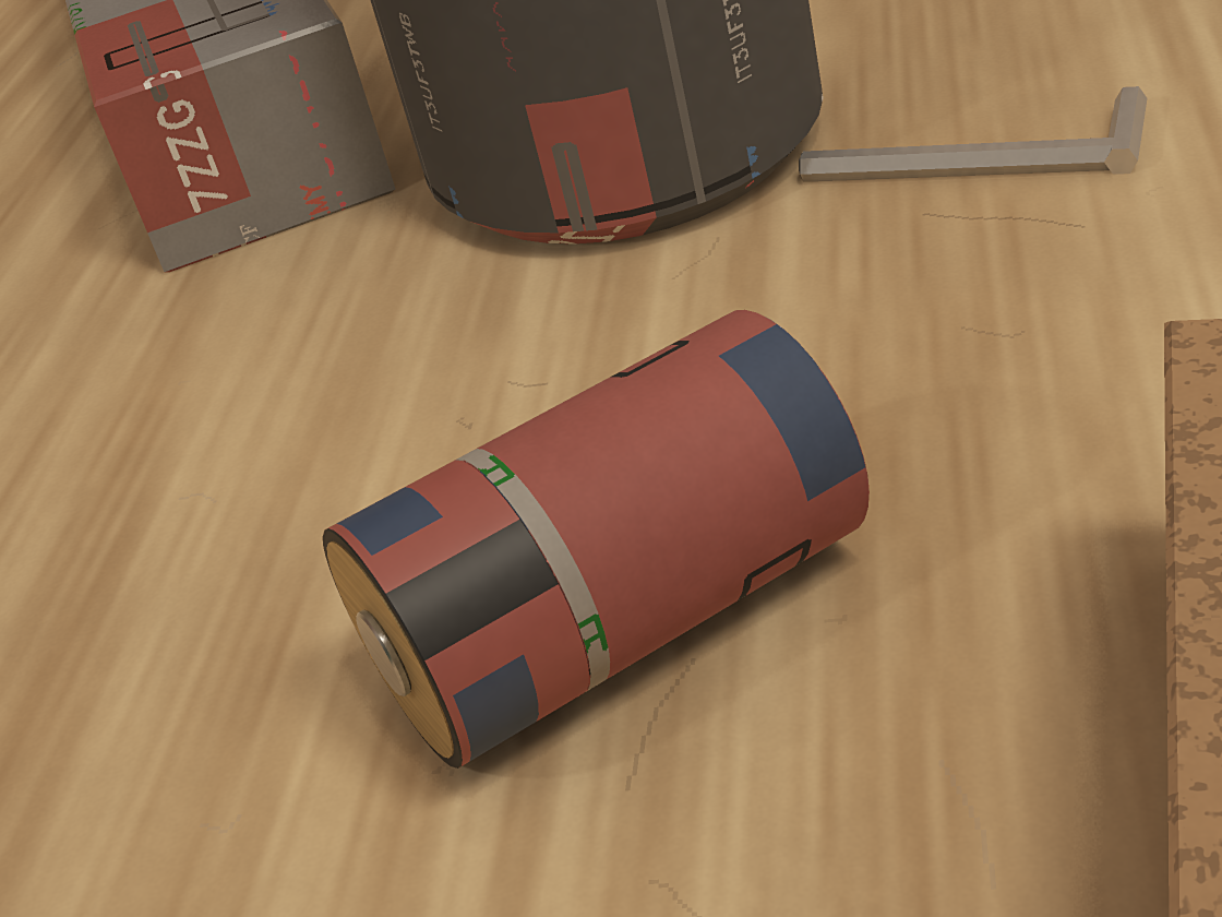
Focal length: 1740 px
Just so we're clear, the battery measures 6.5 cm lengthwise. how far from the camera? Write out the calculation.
Real span ~ 6.5 cm (as stated)
Edges: (372, 660), (834, 390)
Span in the image = sqrt((834 - 372)**2 + (660 - 390)**2) = 535 px
Distance = focal length * real span / span in the image = 1740 * 6.5 / 535 = 21.1 cm
